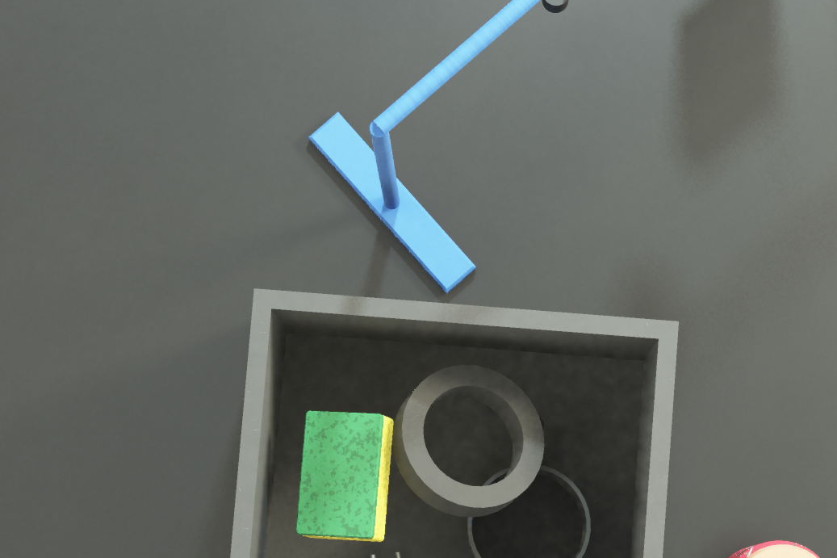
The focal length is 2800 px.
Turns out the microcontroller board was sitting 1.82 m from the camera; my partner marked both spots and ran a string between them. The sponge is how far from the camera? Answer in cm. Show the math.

Actual size ≈ 9.0 cm
Endpoints: (339, 539), (349, 412)
Size in the image = √((349 - 339)² + (539 - 412)²) = 127 px
Distance = focal length × actual size / size in the image = 2800 × 9.0 / 127 = 198.4 cm
